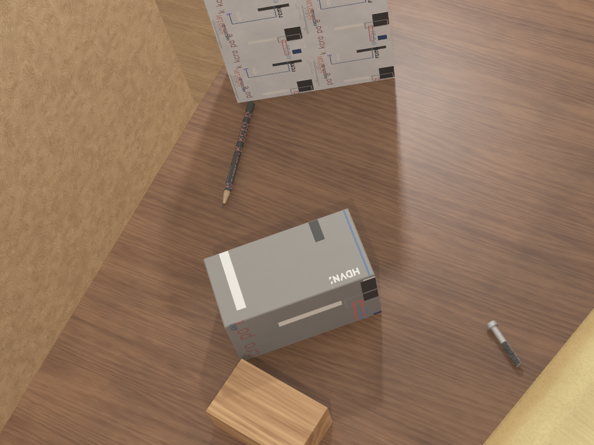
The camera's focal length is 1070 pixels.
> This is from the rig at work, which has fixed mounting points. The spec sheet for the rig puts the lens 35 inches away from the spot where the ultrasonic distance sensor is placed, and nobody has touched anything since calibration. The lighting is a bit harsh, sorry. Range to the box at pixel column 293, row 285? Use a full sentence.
Seen from the camera, the box at pixel column 293, row 285 lies at a depth of 34.2 inches.
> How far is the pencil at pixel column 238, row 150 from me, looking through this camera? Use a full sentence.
The pencil at pixel column 238, row 150 is at a depth of 40.3 inches.
